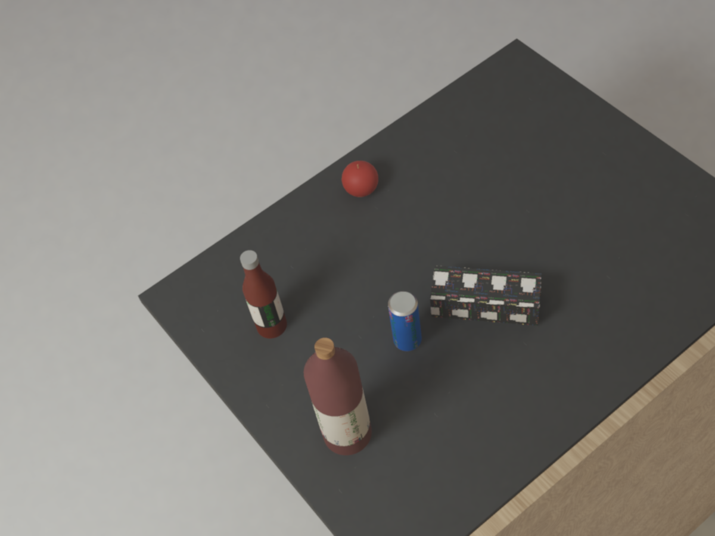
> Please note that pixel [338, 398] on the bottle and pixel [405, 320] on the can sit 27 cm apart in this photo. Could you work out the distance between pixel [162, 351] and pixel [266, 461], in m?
0.49 metres
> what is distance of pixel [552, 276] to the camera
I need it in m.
2.11 metres
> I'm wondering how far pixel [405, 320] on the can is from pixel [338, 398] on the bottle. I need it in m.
0.27 metres
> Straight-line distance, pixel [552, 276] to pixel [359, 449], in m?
0.55 metres
